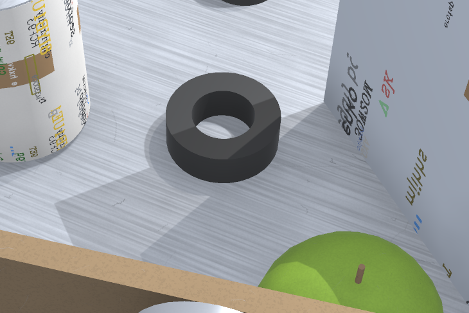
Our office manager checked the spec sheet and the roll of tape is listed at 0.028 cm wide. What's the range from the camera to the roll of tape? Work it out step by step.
0.028 cm can't be right, so I'll go by the picture.
True size ≈ 5.7 cm
Endpoints: (166, 127), (279, 127)
Apparent size = 279 − 166 = 113 px
Focal length ≈ 980 px
Depth = focal length × true size ÷ apparent size = 980 × 5.7 ÷ 113 = 49.4 cm
